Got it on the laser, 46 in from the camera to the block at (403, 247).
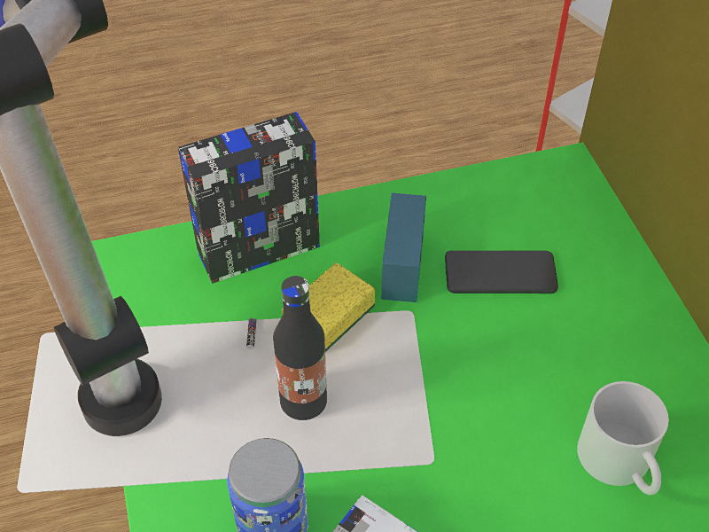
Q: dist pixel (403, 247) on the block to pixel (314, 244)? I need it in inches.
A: 5.4 in
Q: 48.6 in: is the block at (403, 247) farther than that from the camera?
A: no
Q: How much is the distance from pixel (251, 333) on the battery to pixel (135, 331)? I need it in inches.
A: 7.5 in
